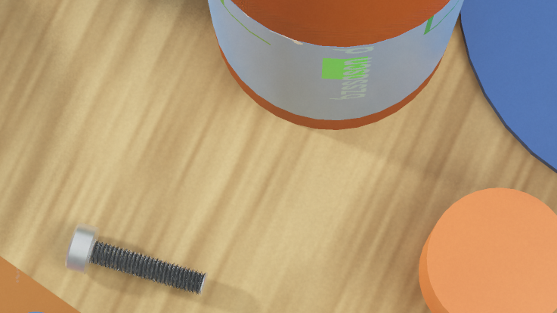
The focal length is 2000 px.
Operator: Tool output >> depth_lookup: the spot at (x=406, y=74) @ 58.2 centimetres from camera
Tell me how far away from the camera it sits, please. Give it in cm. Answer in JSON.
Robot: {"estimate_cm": 58.2}
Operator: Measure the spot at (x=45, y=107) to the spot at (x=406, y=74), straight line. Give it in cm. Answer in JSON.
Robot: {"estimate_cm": 13.2}
